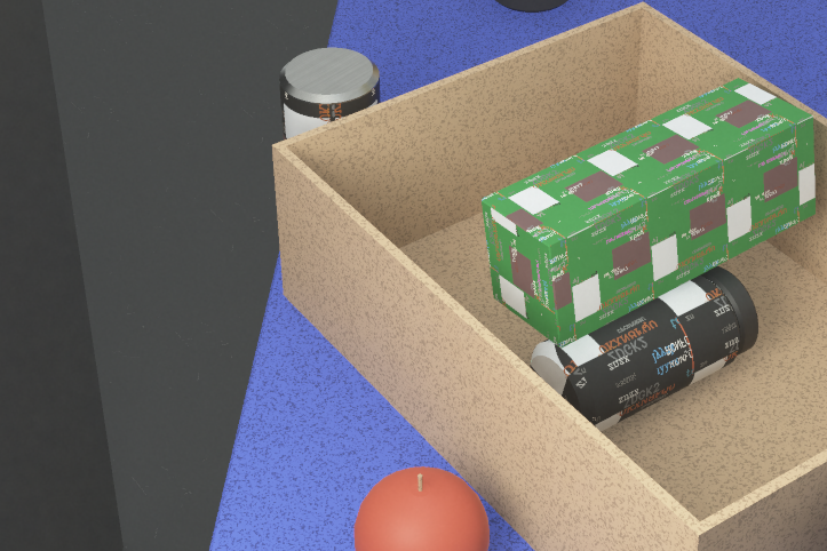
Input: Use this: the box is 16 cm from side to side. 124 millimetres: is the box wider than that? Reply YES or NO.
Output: YES
